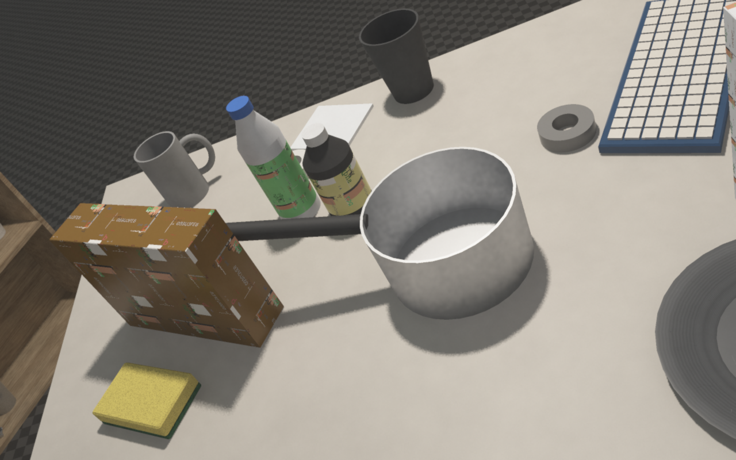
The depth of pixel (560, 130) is 93cm.
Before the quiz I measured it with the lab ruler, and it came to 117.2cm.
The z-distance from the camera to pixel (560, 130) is 117.2cm.
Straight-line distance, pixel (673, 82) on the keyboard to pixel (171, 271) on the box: 78.9cm.
